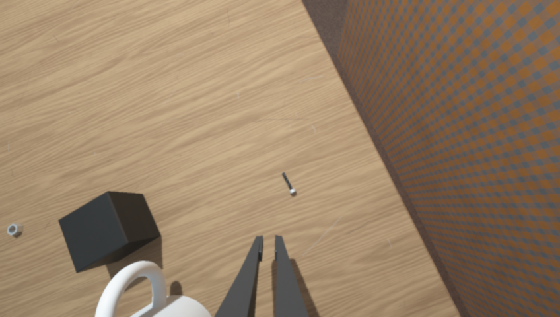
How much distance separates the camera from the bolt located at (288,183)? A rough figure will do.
It's 21 cm away.
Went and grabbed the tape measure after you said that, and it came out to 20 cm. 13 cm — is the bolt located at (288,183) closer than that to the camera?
no
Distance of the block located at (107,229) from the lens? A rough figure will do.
It's 17 cm away.
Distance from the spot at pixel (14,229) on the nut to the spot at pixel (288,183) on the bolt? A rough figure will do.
It comes to 25 cm.
